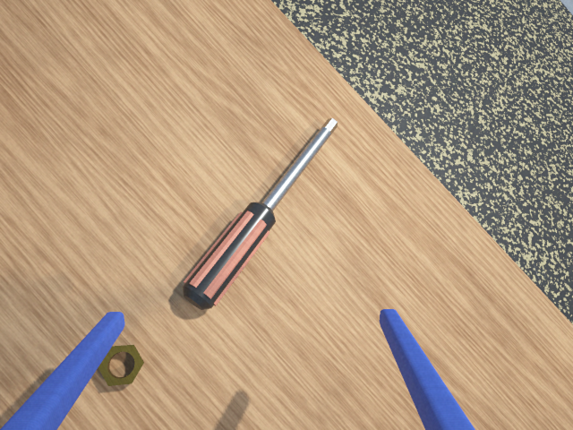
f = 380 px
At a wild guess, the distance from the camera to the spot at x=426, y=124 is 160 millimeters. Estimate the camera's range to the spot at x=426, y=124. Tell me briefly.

Depth: 287 millimeters.

